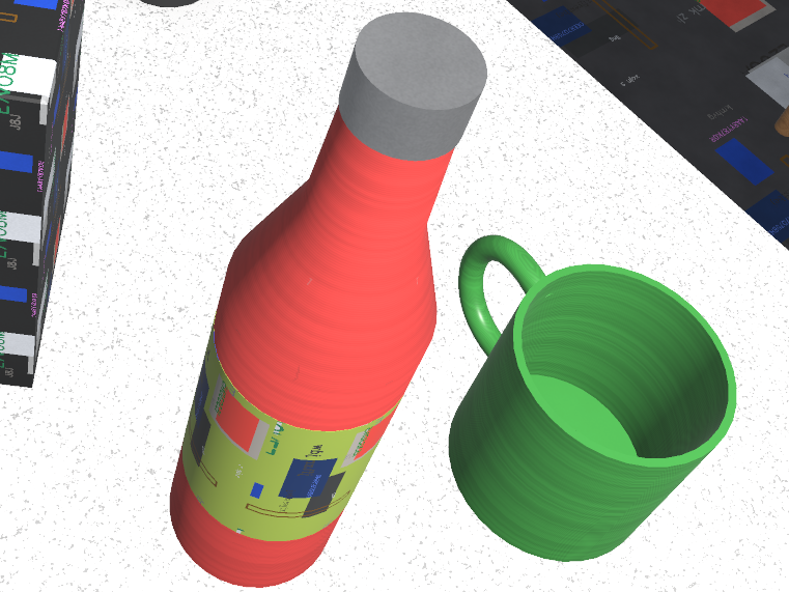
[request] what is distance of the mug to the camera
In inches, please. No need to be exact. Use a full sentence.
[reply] Relative to the camera, the mug sits at a depth of 19 in.
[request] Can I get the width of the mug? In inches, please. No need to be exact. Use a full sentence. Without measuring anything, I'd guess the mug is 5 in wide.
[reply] The mug has a width of 3 in.
